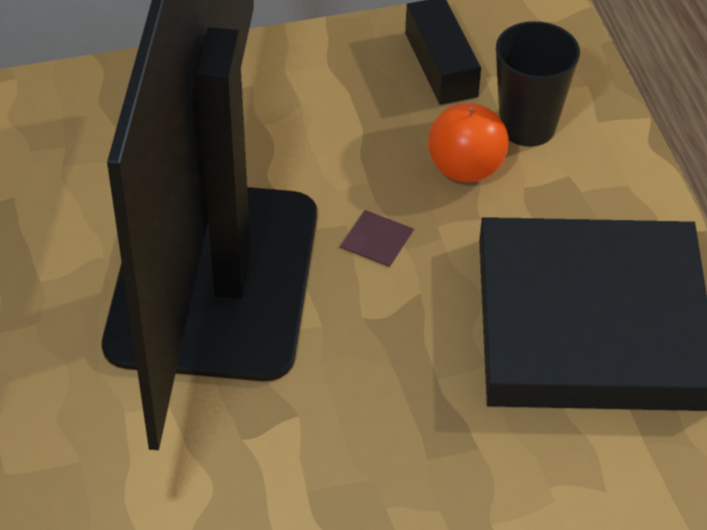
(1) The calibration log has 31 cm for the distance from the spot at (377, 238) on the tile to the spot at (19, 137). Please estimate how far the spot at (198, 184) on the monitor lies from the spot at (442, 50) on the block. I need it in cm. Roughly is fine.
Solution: 33 cm
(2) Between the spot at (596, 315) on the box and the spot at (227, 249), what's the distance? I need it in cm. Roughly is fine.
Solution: 27 cm
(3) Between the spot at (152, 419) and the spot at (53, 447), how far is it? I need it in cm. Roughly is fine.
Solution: 16 cm
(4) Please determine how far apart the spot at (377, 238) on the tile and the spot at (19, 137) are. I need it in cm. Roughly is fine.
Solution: 31 cm
